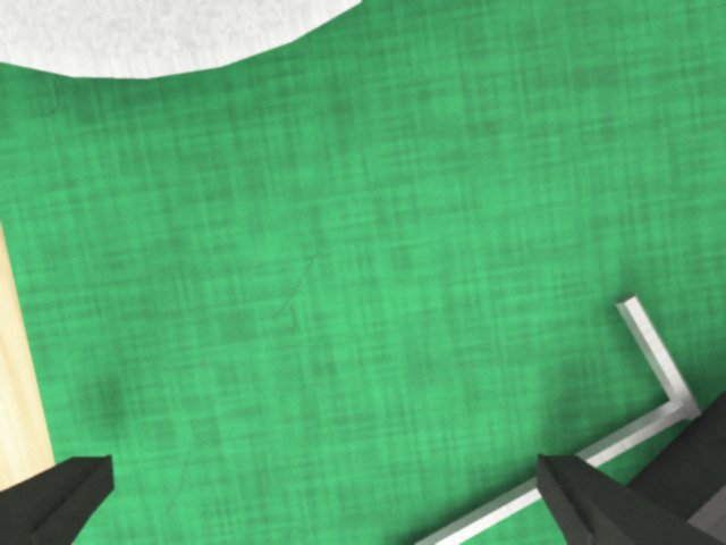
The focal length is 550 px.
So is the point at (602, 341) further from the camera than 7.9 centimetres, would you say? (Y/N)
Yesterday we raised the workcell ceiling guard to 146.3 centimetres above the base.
Y.
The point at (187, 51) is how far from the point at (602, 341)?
10.4 centimetres.
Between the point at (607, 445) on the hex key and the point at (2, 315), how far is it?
14 centimetres.
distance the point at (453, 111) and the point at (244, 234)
5.3 centimetres.
